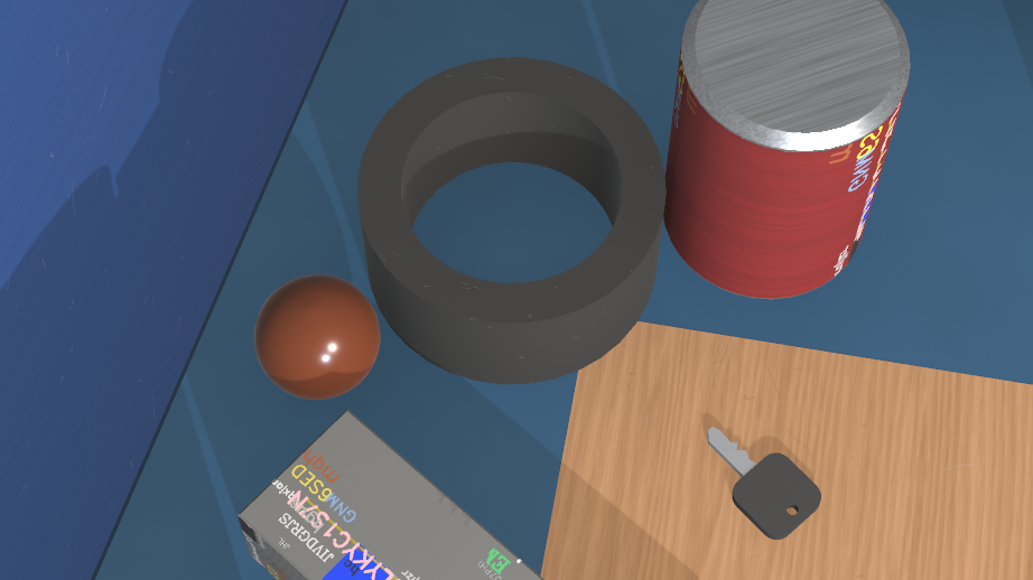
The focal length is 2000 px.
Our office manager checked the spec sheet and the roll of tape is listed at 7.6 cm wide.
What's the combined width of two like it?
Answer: 15.2 cm.
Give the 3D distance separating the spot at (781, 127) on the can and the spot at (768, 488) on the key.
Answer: 9.8 cm.
